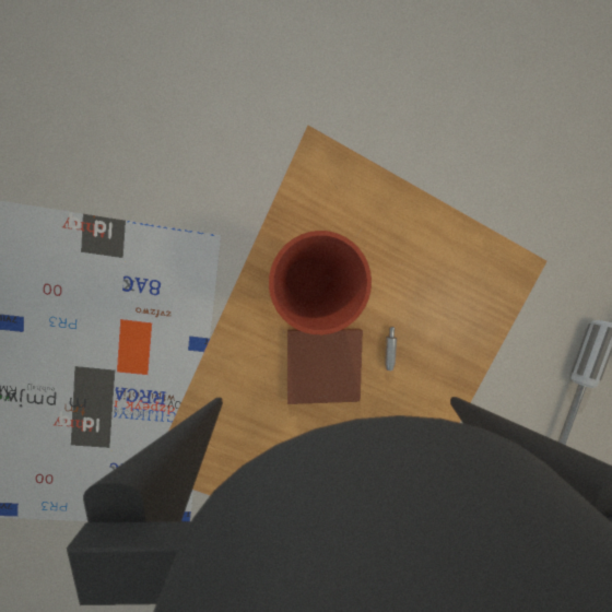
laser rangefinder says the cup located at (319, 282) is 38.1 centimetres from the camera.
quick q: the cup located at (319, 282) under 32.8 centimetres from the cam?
no
